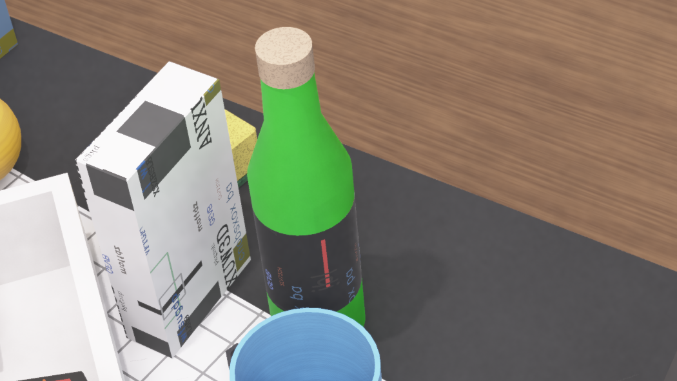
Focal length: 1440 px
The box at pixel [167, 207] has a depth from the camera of 836 millimeters.
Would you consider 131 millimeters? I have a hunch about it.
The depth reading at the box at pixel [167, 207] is 836 millimeters.
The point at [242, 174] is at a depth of 999 millimeters.
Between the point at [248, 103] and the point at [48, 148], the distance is 1011 millimeters.
